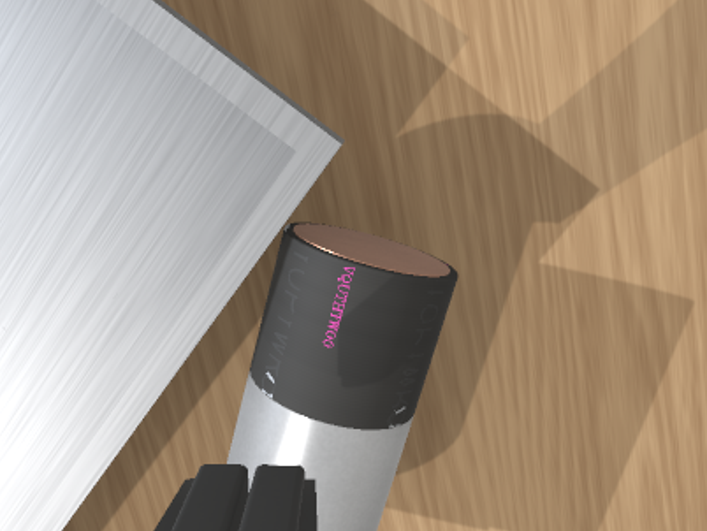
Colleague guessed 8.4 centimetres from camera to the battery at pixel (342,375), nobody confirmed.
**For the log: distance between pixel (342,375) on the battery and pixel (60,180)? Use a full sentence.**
In the real scene, pixel (342,375) on the battery and pixel (60,180) are separated by 7.1 centimetres, point to point.

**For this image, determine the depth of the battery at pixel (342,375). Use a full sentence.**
The scene depth at the battery at pixel (342,375) is 10.5 centimetres.

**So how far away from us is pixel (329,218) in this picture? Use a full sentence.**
Pixel (329,218) has a depth from the camera of 13.2 centimetres.

